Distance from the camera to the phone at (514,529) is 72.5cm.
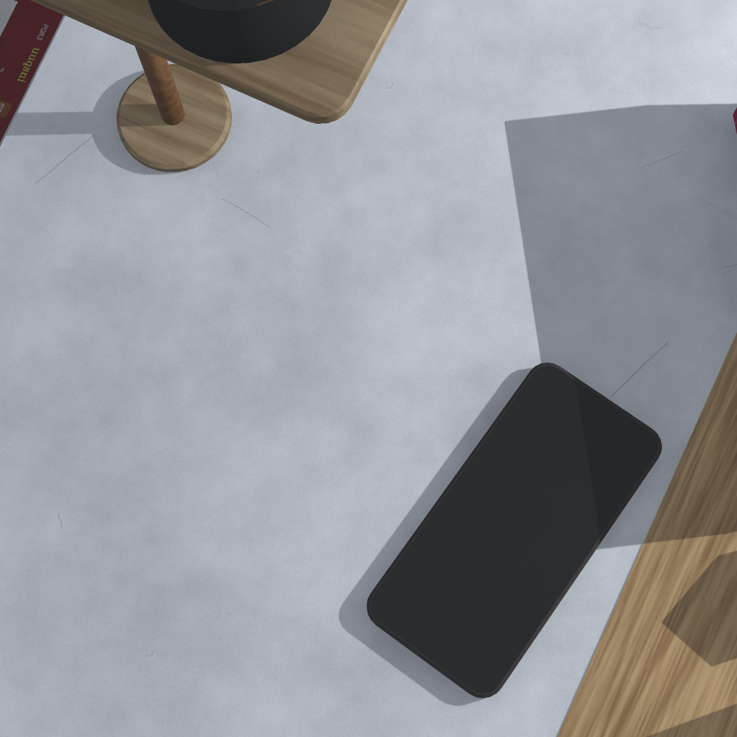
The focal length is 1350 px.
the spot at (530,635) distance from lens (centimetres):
71
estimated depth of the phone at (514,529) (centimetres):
72.5
